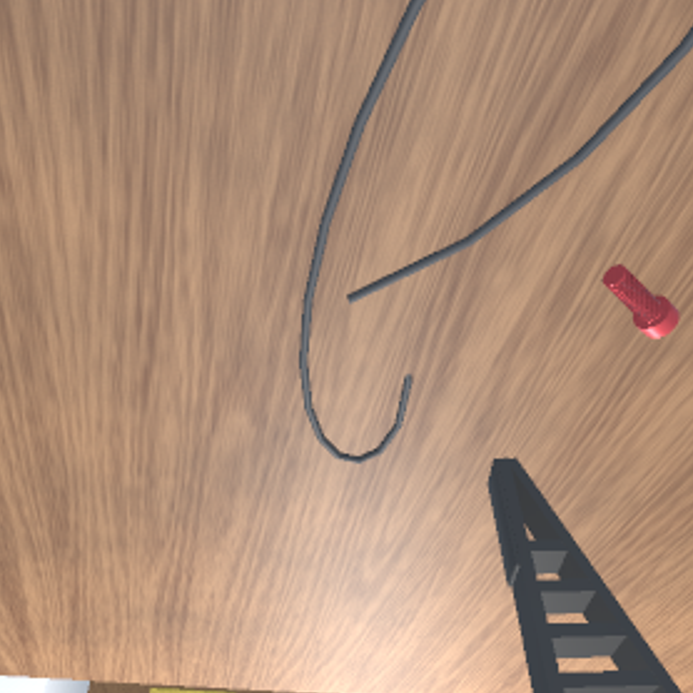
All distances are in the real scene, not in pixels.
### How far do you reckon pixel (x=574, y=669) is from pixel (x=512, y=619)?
10 cm.

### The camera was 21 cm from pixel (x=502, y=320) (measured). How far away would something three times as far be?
63 cm.

